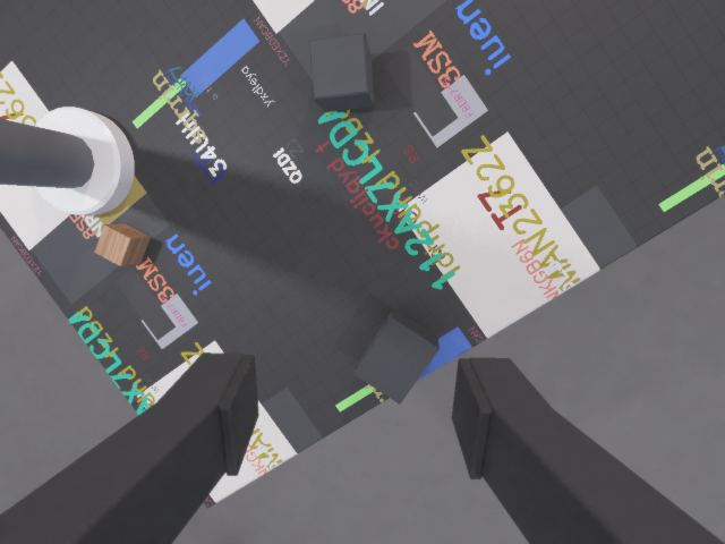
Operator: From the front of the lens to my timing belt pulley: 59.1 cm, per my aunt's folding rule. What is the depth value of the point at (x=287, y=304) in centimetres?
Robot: 35.8 cm
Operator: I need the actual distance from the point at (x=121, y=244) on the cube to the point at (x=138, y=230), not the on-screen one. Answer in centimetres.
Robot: 2.9 cm
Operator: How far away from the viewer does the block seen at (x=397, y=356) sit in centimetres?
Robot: 31.9 cm
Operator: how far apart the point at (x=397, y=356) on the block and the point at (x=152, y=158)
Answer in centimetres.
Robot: 27.1 cm
